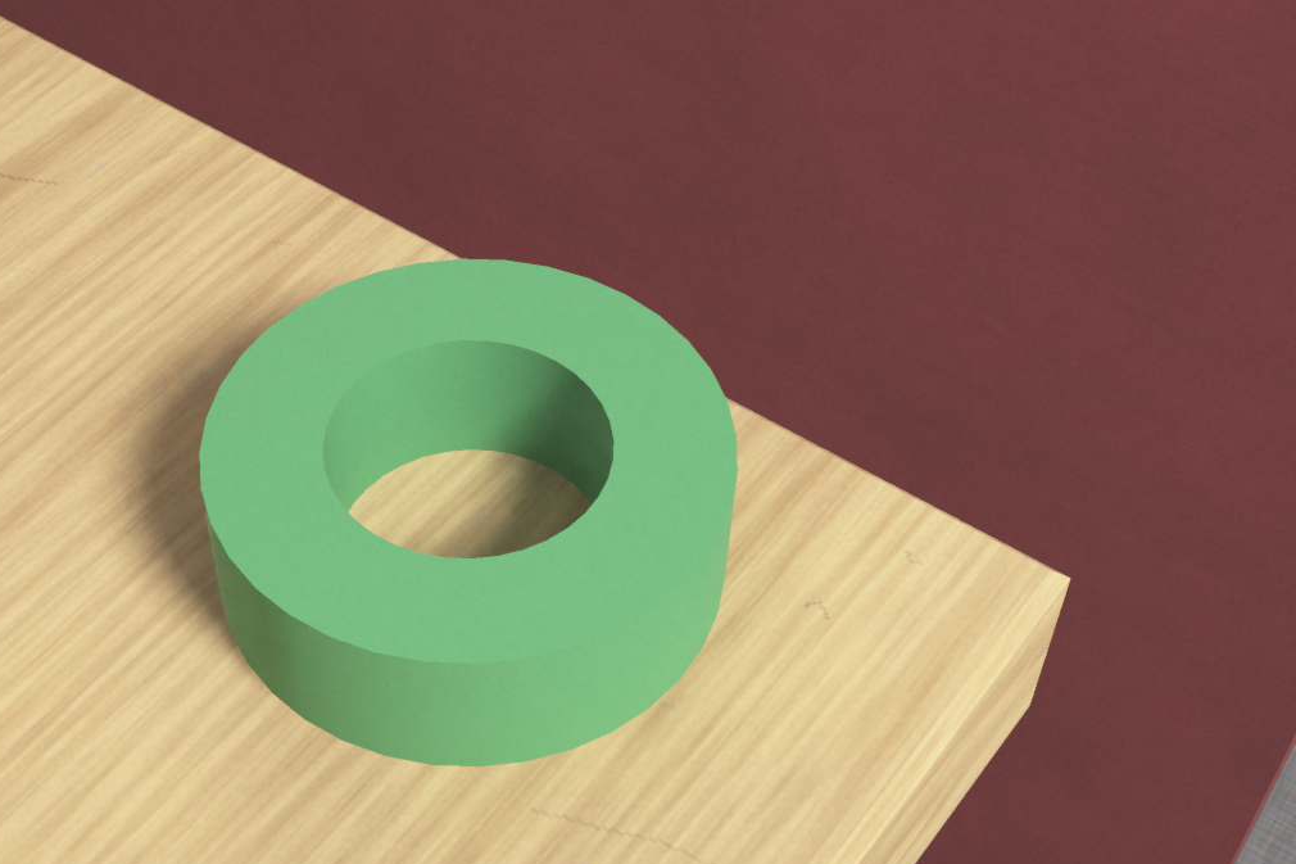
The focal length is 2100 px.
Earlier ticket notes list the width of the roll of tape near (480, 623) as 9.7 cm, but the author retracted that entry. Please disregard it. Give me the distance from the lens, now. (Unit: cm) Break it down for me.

Real span ~ 5.6 cm
Endpoints: (205, 512), (732, 512)
Span in the image = 732 - 205 = 527 px
Depth = focal length * real span / span in the image = 2100 * 5.6 / 527 = 22.3 cm
